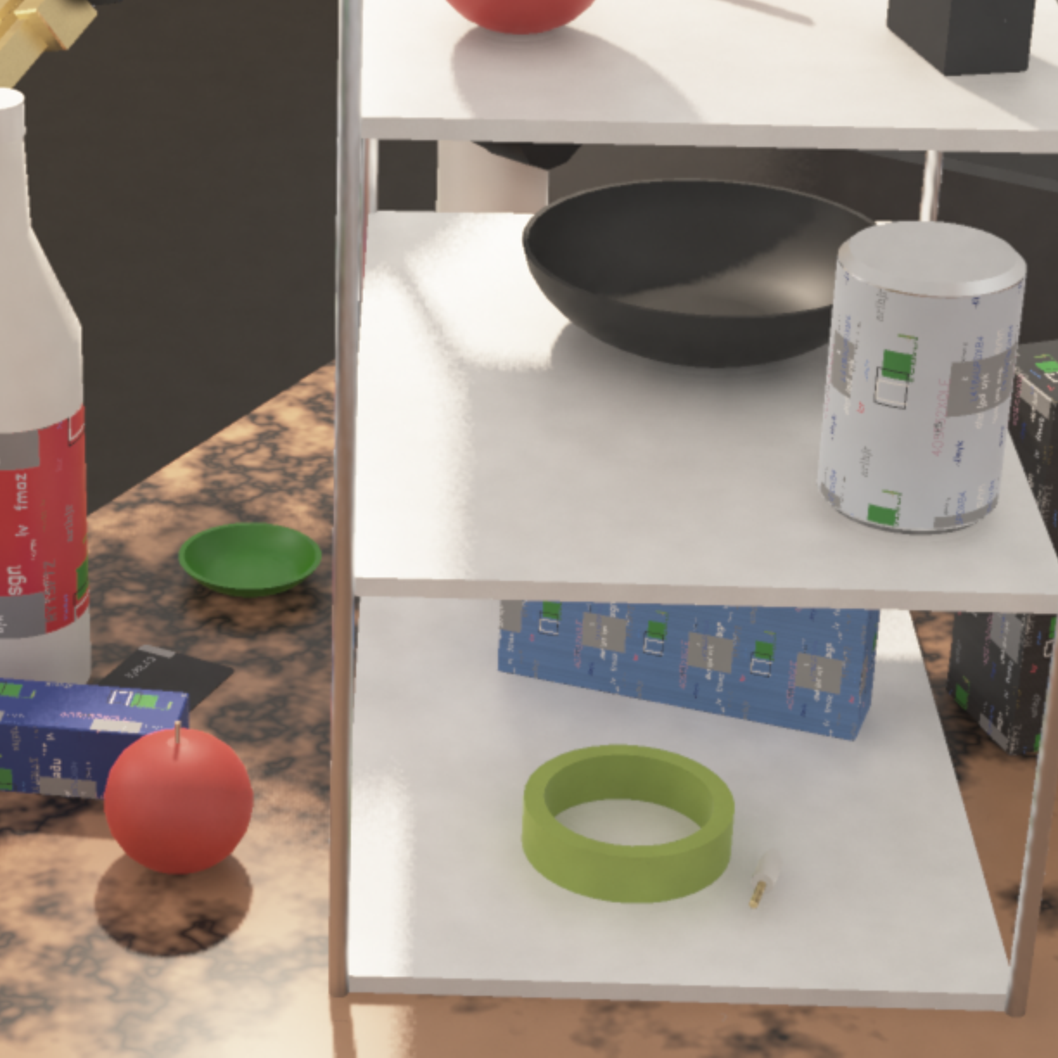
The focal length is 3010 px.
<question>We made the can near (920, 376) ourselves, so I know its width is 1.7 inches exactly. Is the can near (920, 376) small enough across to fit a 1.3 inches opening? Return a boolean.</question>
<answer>false</answer>
